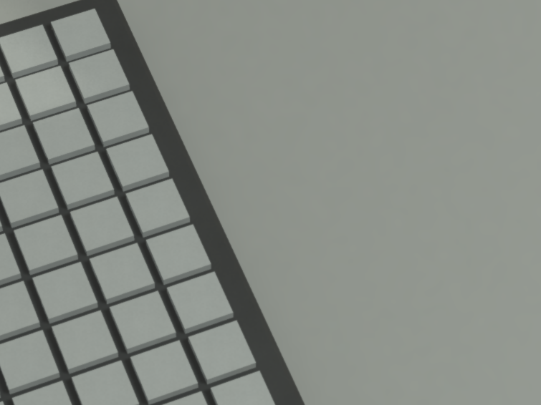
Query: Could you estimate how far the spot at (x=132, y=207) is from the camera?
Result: about 615 millimetres
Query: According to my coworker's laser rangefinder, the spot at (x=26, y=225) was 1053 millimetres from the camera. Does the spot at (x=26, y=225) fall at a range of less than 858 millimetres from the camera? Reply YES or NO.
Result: NO
